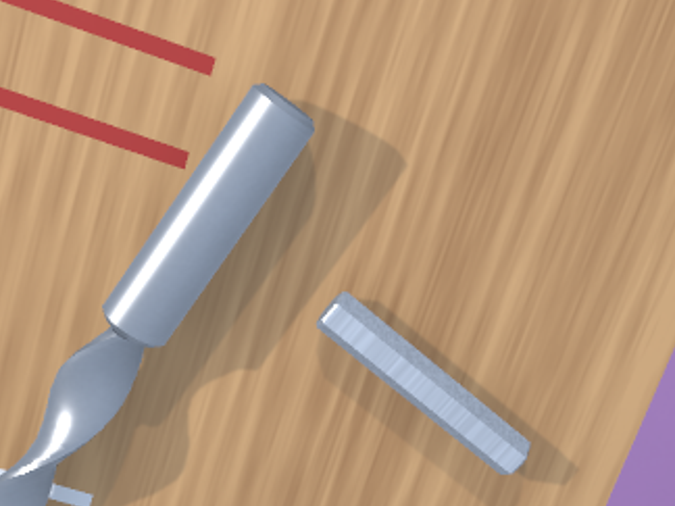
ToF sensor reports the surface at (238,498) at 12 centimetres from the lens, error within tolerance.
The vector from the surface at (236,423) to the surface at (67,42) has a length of 4.8 centimetres.
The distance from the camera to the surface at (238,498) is 12 centimetres.
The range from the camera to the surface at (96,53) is 11.1 centimetres.
